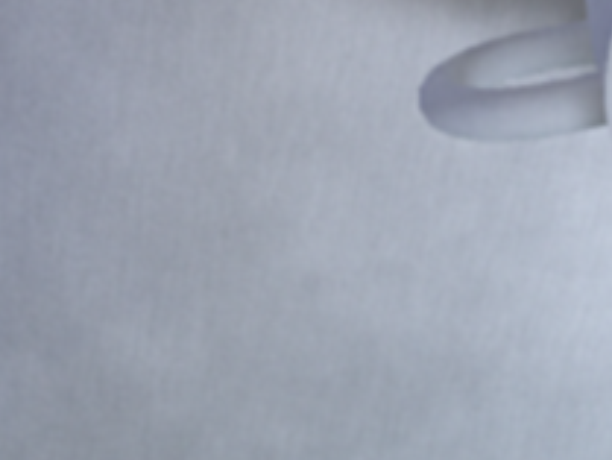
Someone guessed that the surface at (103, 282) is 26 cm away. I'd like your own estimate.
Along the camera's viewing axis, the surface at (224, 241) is 30.3 cm out.
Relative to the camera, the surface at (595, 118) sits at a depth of 19.1 cm.
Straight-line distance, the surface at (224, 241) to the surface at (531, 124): 12.8 cm.
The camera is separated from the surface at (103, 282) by 31.4 cm.
